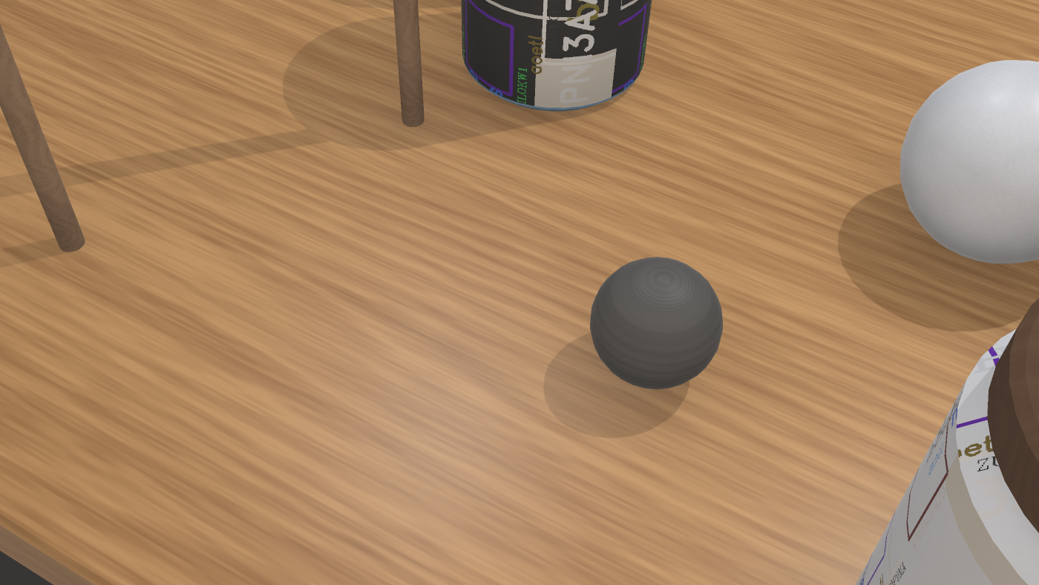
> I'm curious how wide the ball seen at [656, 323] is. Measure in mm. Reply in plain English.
The true width of the ball seen at [656, 323] is 39 millimetres.
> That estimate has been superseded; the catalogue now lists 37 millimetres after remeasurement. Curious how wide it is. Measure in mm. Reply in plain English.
Edge to edge, the ball seen at [656, 323] spans 37 millimetres.
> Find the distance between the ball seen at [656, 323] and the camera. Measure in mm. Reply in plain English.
The depth of the ball seen at [656, 323] is 299 millimetres.
